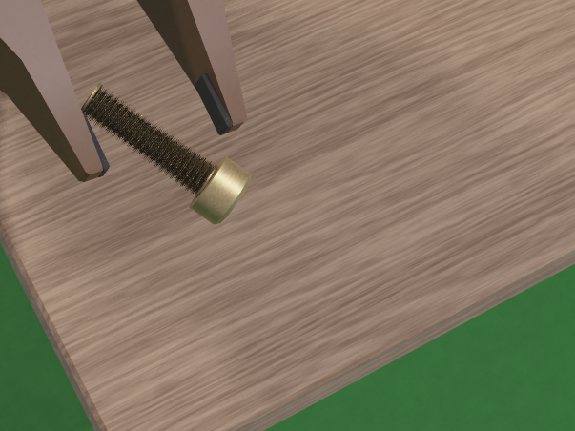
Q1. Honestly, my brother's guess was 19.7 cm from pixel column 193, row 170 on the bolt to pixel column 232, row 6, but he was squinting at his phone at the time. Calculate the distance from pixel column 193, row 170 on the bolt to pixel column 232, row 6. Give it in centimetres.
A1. about 20.9cm

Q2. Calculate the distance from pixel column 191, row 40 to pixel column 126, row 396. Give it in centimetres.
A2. about 15.1cm

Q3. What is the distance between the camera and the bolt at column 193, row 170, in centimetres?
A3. about 30.4cm

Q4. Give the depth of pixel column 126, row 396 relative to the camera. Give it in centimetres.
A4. about 40.2cm

